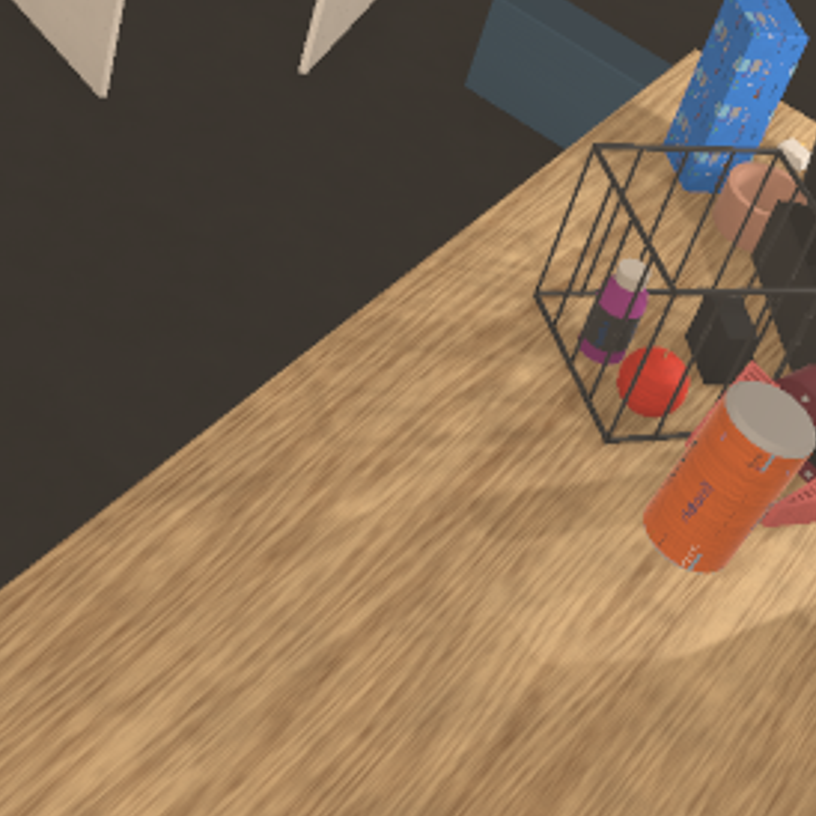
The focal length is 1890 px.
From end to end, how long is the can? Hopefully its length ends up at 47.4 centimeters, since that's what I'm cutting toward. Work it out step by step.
Distance ≈ 121.1 cm
Edge pixels: (671, 559), (787, 396)
Size in pixels = √((787 - 671)² + (559 - 396)²) = 200 px
Actual size = distance · size in pixels / focal length = 121.1 · 200 / 1890 = 12.8 cm
